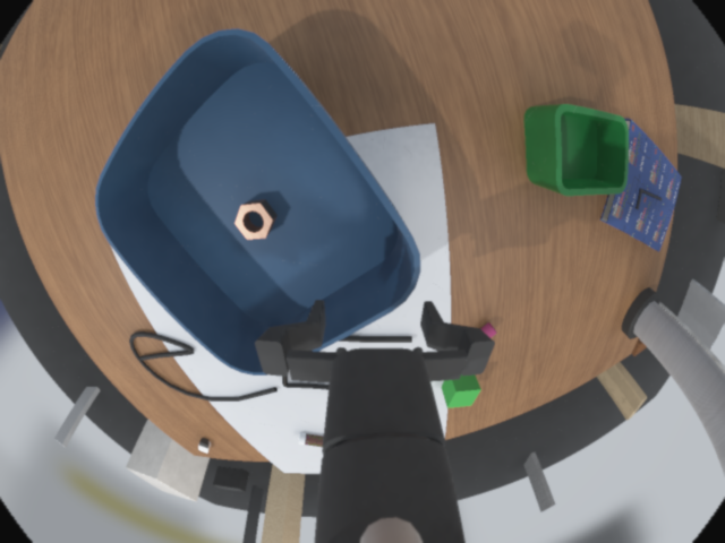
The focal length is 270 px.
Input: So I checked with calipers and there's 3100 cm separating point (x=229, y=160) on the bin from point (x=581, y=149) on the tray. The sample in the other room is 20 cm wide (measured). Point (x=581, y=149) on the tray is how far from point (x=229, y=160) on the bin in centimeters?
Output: That 3100 cm doesn't fit this picture. I'd estimate 29.5 cm.
